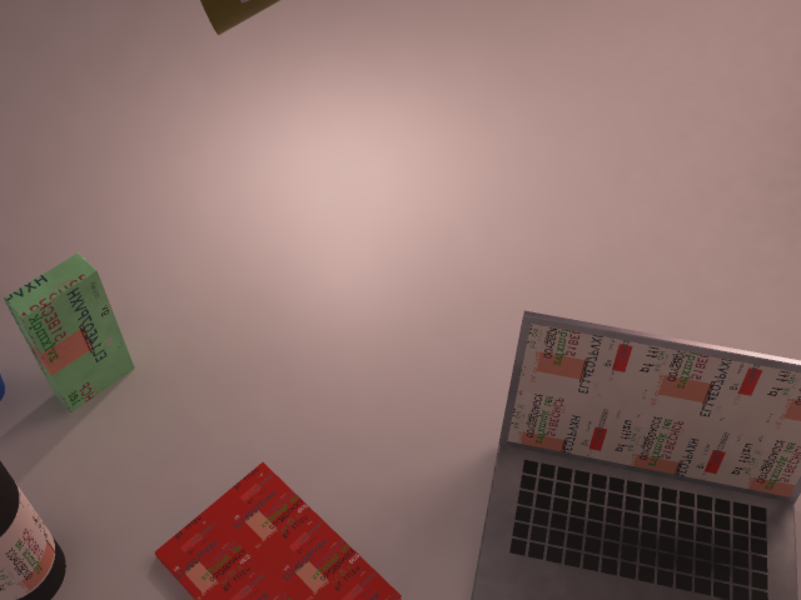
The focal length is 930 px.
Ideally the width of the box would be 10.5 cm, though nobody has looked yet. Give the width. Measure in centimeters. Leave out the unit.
9.2
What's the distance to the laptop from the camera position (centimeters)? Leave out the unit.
102.5
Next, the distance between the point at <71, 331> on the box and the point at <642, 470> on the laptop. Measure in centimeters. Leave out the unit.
64
